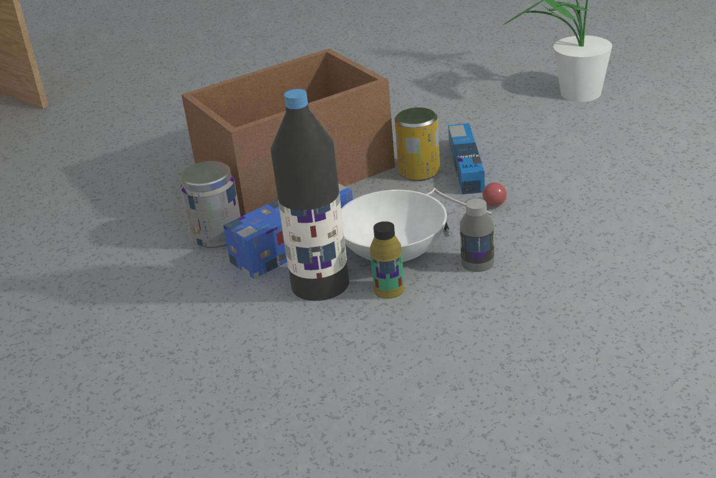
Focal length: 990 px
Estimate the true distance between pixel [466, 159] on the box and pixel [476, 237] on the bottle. 0.28m
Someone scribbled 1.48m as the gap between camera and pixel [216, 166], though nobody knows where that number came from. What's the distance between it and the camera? 1.59m
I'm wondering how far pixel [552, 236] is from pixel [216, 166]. 0.55m
